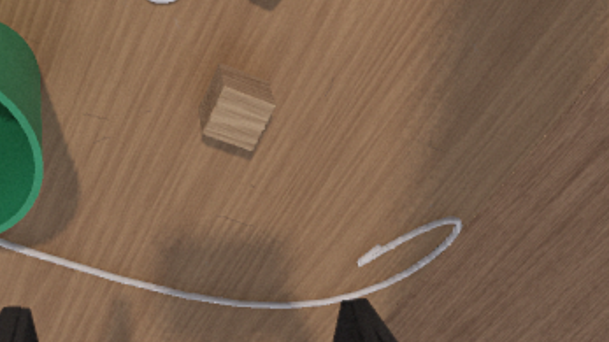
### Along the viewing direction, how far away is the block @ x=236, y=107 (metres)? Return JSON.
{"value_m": 0.297}

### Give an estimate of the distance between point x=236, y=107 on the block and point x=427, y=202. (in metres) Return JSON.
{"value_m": 0.138}

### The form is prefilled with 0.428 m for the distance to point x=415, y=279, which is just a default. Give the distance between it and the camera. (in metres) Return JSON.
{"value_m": 0.413}

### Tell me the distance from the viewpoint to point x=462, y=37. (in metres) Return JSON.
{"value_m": 0.333}

